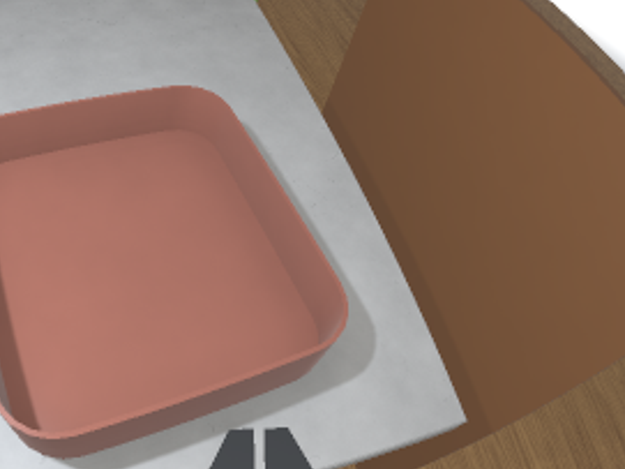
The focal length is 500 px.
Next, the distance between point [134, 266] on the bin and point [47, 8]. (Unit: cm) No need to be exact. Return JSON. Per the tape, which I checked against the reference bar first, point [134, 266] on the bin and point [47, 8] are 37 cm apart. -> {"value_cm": 37}
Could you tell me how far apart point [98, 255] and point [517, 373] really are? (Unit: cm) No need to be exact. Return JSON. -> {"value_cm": 44}
